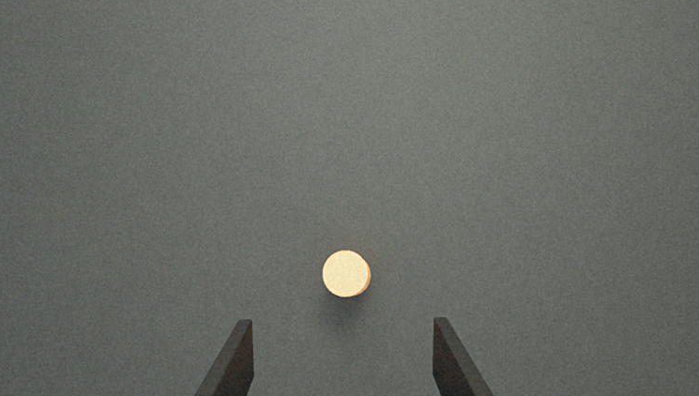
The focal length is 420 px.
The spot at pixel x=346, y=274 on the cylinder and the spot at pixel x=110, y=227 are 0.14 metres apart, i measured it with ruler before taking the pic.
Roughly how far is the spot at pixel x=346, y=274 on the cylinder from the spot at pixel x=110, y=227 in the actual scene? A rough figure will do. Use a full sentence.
The direct distance between the spot at pixel x=346, y=274 on the cylinder and the spot at pixel x=110, y=227 works out to 0.14 metres.
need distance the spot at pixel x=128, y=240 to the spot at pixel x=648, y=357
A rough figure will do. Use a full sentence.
As the crow flies, the spot at pixel x=128, y=240 to the spot at pixel x=648, y=357 is 0.27 metres.
